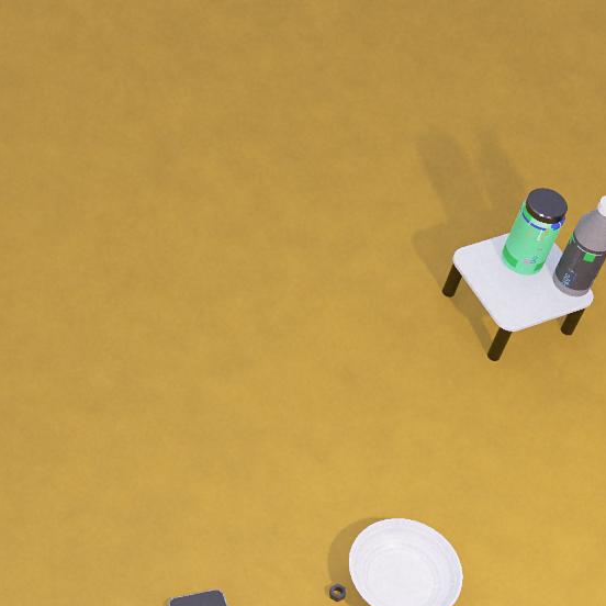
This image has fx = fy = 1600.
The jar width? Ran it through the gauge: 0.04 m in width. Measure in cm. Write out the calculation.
Actual size = 4.0 cm (from the question)
So the width is 4.0 cm.
